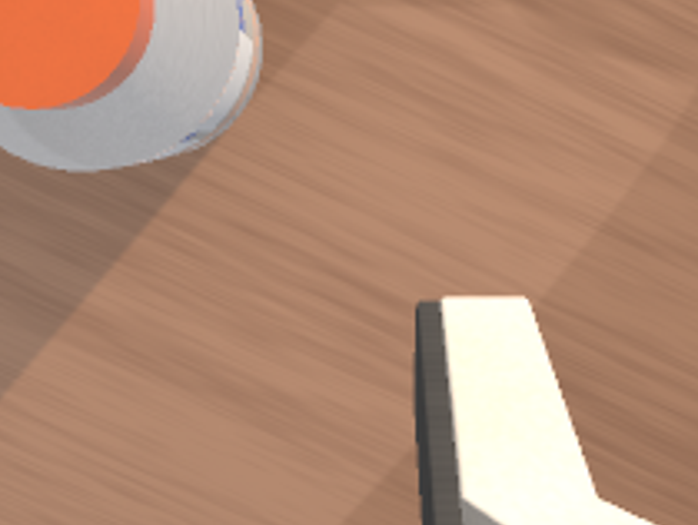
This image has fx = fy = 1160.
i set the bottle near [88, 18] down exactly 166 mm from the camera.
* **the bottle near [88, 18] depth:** 166 mm
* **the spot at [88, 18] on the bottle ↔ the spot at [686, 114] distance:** 168 mm
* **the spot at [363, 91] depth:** 281 mm
